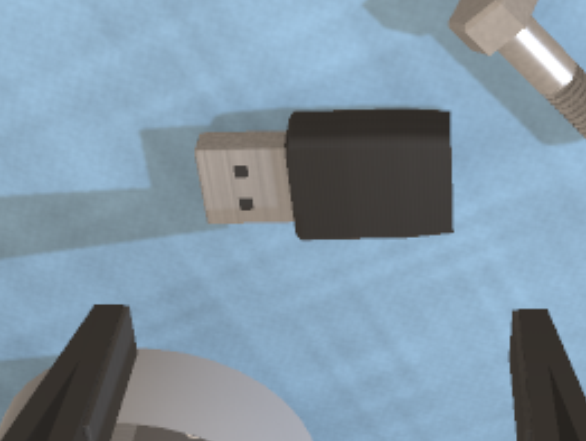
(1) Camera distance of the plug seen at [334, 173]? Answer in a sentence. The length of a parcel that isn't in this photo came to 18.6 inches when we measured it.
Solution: That's 5.5 inches.
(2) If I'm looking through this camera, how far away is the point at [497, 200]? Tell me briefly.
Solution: Close to 5.9 inches.
